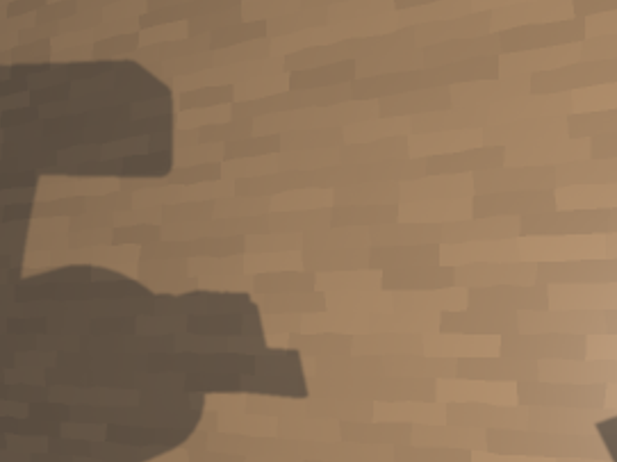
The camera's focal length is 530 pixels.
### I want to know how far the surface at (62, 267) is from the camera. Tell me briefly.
Estimated at 0.293 meters.

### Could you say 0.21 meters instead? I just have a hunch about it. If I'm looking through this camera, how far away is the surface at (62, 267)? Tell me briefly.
Looks like 0.293 meters.

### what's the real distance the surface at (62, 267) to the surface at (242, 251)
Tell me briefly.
Roughly 0.11 meters in a straight line.

